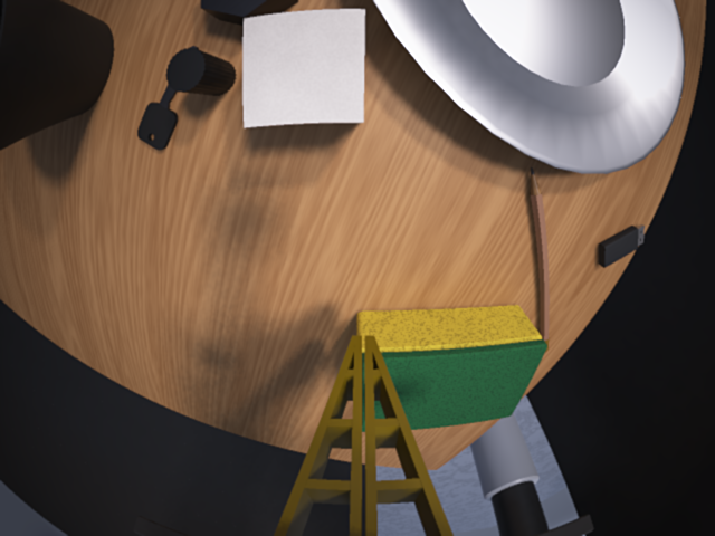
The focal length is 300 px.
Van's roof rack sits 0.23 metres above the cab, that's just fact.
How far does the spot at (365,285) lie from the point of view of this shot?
0.159 metres.
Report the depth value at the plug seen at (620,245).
0.14 metres.
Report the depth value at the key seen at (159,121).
0.111 metres.
